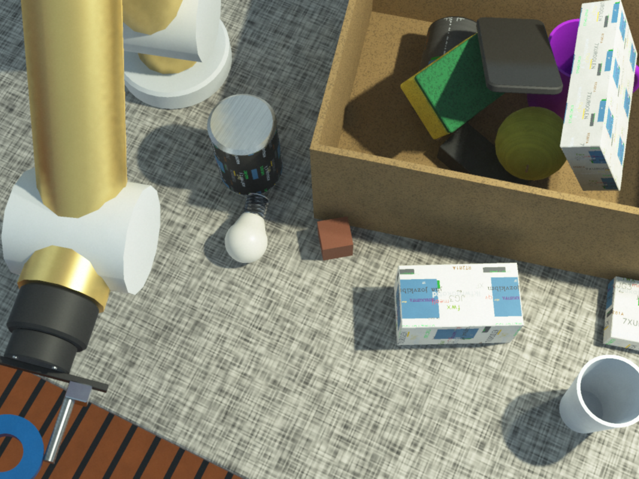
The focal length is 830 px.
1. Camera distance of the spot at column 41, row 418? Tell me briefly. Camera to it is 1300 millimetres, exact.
Along the camera's viewing axis, the spot at column 41, row 418 is 1300 millimetres out.
